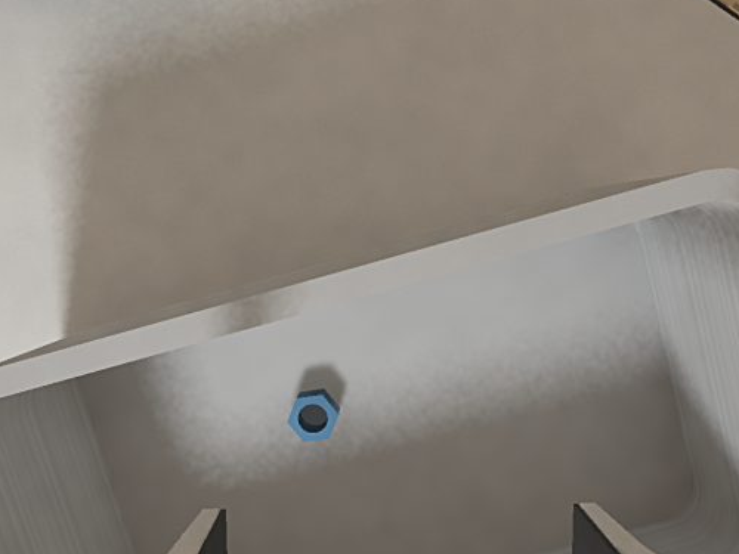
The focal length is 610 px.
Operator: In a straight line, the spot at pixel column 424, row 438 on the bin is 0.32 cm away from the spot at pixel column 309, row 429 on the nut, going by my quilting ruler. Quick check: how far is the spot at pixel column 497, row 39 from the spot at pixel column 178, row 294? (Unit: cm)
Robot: 14.4 cm
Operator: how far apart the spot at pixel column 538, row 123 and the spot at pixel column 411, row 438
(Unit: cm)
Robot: 12.1 cm
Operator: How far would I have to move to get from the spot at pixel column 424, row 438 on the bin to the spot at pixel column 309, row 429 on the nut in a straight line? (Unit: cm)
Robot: It looks closer to 4.2 cm, so I'd double-check that 0.32 cm.
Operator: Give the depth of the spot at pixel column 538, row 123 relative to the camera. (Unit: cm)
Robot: The depth is 21.5 cm.
